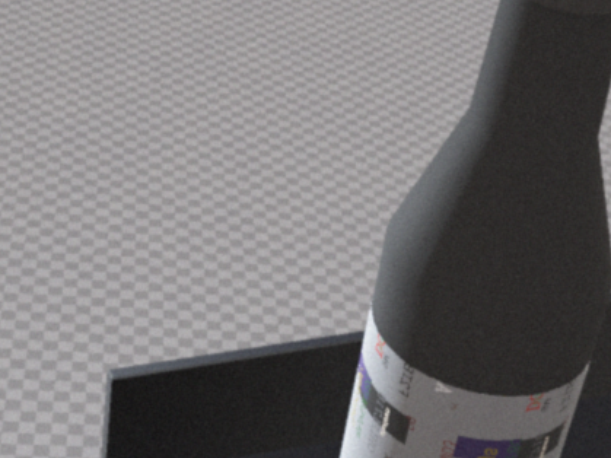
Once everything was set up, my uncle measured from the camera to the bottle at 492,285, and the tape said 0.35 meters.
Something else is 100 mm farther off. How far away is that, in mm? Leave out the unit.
450
